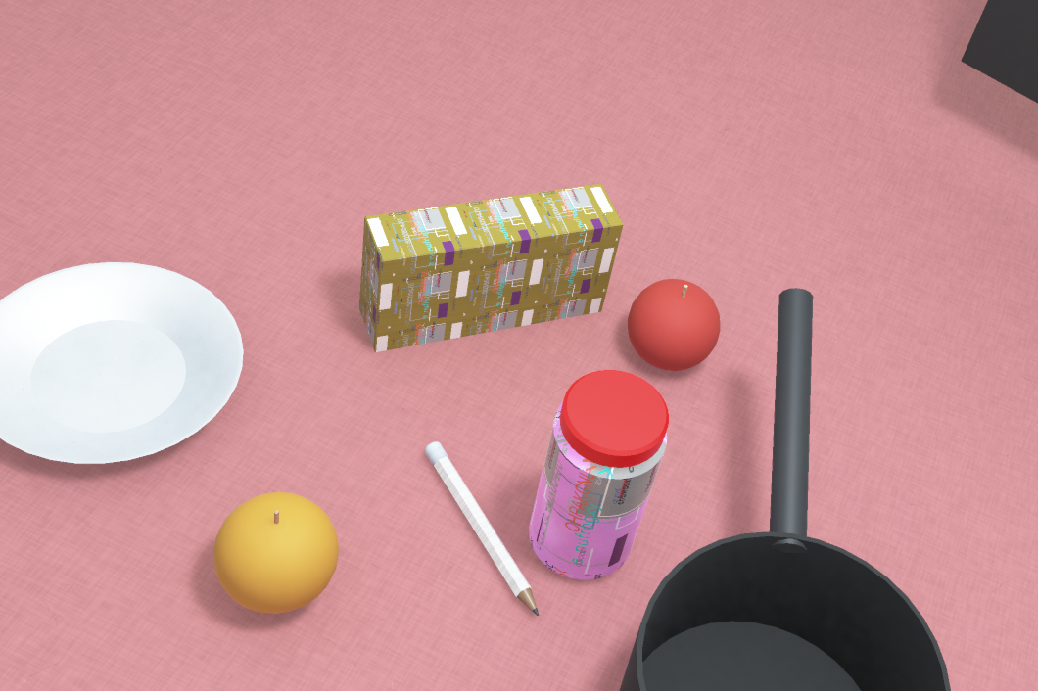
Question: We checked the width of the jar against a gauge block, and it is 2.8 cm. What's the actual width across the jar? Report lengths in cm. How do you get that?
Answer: Actual size ≈ 2.8 cm, as given
There's nothing to calculate: the width is 2.8 cm.
